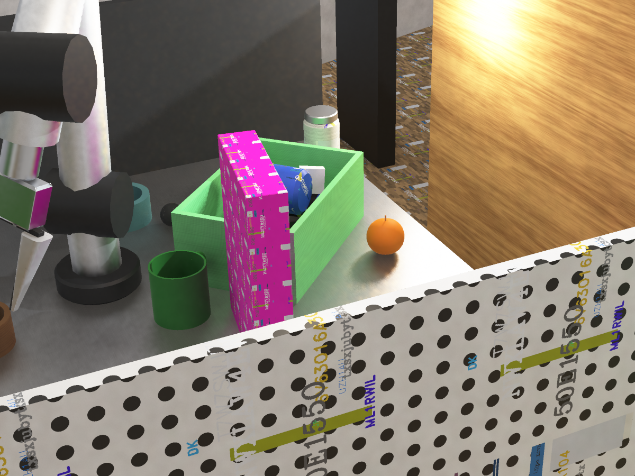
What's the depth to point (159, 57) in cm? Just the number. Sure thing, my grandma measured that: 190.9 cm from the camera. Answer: 190.9
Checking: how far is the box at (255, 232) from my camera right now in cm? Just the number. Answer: 129.6
